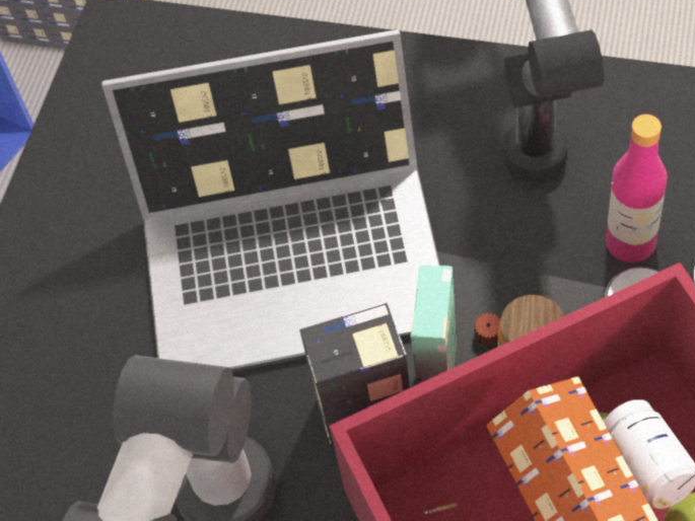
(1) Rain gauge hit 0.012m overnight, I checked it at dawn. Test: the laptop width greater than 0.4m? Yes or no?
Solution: No.
